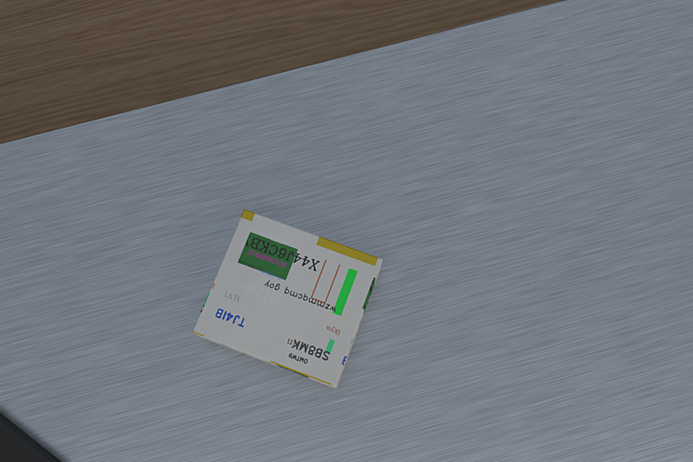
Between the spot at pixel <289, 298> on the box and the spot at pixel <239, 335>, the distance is 3.4 cm.
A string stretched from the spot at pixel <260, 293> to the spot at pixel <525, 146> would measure 19 cm.
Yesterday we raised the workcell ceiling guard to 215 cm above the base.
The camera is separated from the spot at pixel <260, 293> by 41.6 cm.
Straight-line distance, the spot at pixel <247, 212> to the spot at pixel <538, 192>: 17.9 cm.
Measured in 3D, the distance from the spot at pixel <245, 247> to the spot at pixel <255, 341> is 5.3 cm.
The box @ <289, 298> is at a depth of 41.5 cm.
